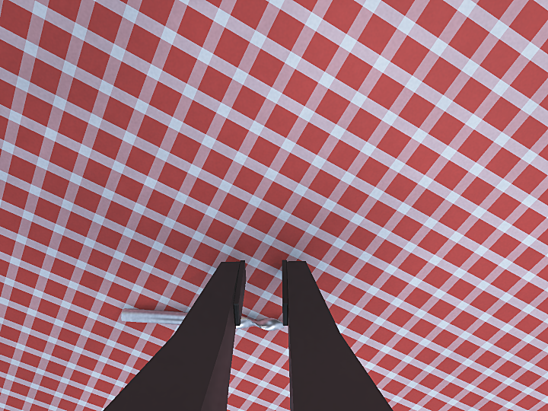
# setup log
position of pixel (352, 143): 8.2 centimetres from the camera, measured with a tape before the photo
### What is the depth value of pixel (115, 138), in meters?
The distance between the lens and pixel (115, 138) is 0.083 meters.

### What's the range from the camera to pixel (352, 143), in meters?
Pixel (352, 143) has a depth from the camera of 0.082 meters.

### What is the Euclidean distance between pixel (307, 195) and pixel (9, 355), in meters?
Pixel (307, 195) and pixel (9, 355) are 0.105 meters apart.

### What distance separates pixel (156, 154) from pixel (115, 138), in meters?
From pixel (156, 154) to pixel (115, 138) it is 0.009 meters.

